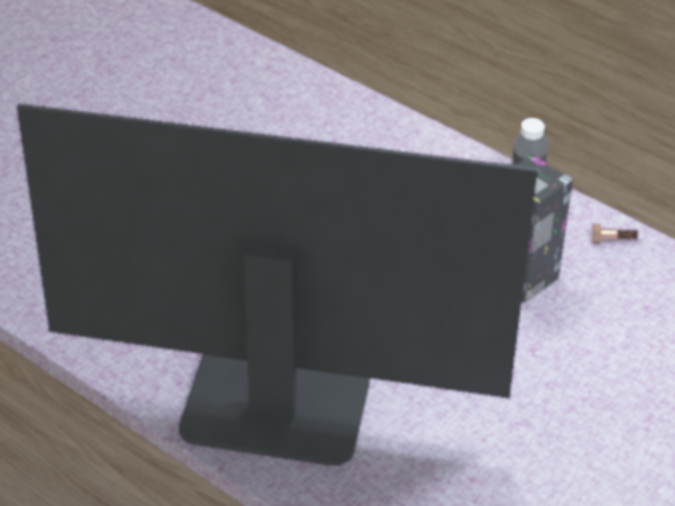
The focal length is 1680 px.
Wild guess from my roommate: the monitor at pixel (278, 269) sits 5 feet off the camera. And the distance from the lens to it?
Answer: Approximately 6.2 feet
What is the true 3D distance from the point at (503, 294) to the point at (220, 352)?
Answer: Approximately 1.2 feet
